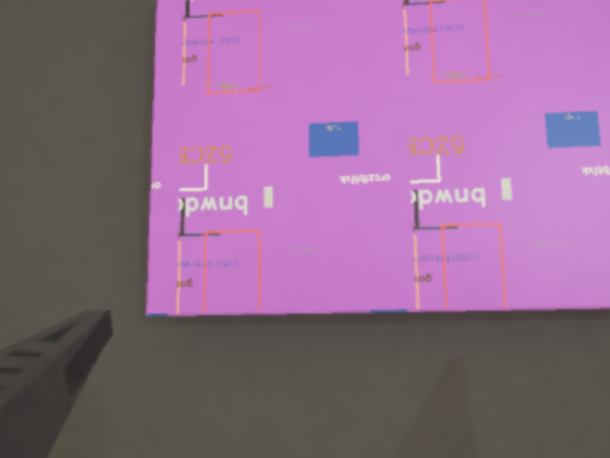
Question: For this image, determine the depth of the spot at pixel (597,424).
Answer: The distance from the camera to the spot at pixel (597,424) is 17.9 centimetres.

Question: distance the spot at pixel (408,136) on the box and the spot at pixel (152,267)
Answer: The distance from the spot at pixel (408,136) on the box to the spot at pixel (152,267) is 8.9 centimetres.

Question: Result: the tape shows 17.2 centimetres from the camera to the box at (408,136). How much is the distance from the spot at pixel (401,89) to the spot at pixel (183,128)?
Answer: As the crow flies, the spot at pixel (401,89) to the spot at pixel (183,128) is 7.1 centimetres.

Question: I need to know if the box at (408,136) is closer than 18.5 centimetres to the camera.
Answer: Yes

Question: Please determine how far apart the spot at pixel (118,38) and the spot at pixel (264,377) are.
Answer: The spot at pixel (118,38) and the spot at pixel (264,377) are 13.6 centimetres apart.

